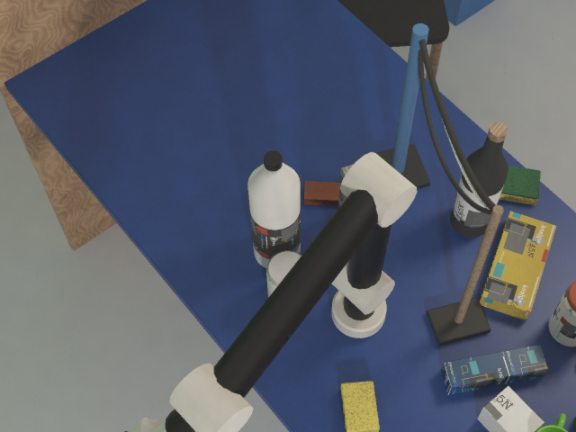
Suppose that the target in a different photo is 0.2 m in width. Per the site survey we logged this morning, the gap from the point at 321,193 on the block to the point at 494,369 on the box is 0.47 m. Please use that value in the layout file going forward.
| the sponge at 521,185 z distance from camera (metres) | 1.81 |
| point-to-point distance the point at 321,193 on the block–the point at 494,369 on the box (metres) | 0.47 |
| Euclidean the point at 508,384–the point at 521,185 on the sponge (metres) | 0.4 |
